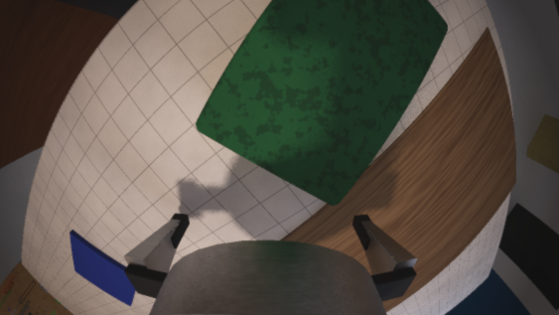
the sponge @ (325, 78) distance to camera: 7 cm
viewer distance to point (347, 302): 4 cm
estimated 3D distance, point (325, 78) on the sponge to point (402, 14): 5 cm
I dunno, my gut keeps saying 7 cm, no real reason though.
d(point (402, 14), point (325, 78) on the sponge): 5 cm
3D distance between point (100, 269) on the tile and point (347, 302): 24 cm
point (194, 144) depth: 11 cm
